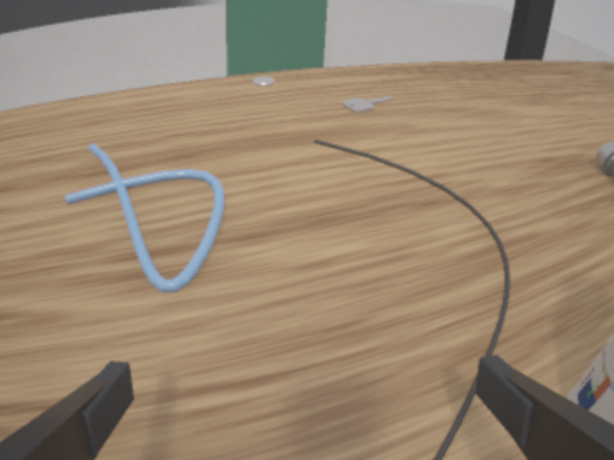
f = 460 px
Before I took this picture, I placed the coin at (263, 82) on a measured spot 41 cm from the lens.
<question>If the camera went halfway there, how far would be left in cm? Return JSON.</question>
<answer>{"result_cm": 20.5}</answer>
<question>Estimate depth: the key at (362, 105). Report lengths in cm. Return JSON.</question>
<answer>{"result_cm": 37.4}</answer>
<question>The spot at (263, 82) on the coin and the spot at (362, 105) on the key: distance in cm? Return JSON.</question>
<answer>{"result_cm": 10}</answer>
